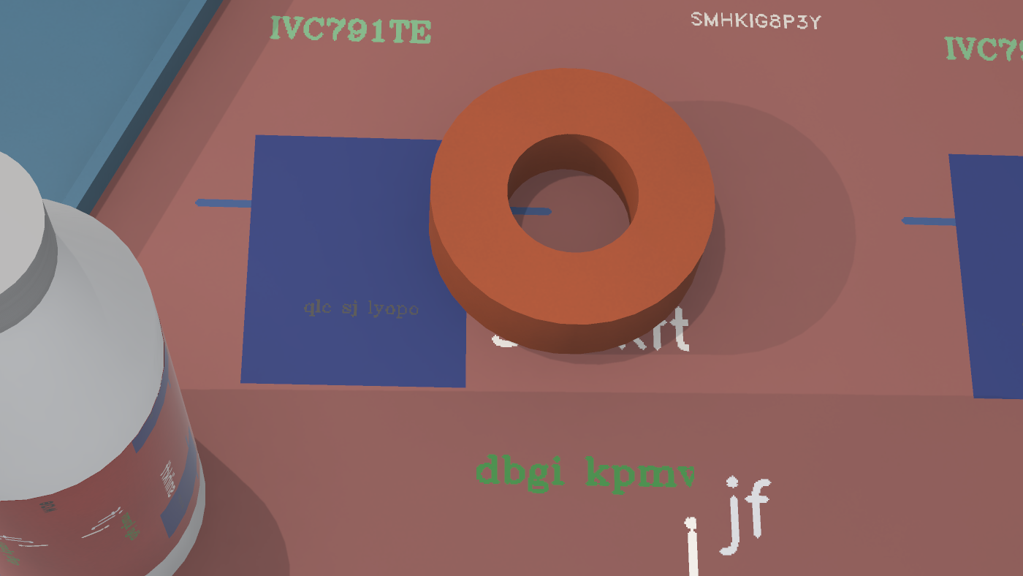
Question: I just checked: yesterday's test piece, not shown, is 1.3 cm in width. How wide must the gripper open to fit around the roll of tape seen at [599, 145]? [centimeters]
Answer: 6.9 cm

